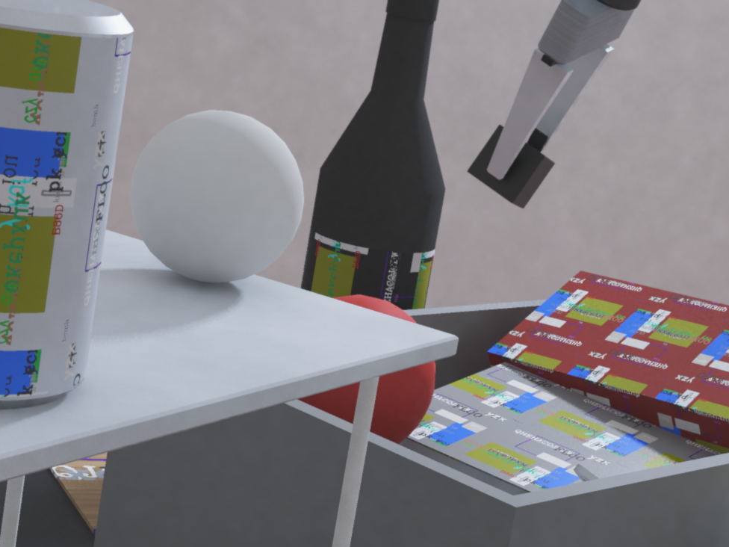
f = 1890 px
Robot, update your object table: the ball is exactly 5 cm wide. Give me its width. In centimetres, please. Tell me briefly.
Measured across, the ball comes to 5 cm.
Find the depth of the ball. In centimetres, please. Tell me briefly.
Seen from the camera, the ball lies at a depth of 54 cm.
